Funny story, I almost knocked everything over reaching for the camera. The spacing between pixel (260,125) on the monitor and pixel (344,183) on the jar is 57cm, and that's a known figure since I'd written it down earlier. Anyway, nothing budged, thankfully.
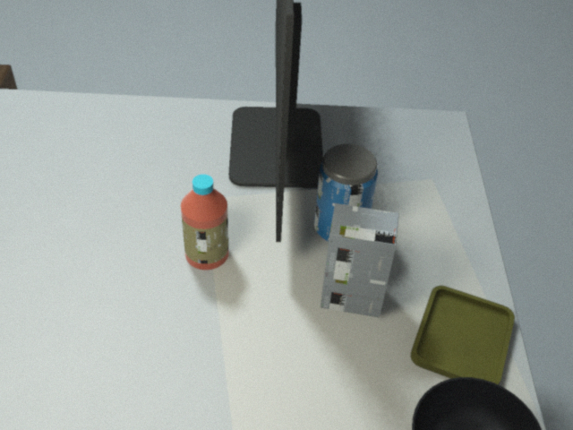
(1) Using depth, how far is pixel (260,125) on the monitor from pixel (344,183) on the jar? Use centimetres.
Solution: 57cm
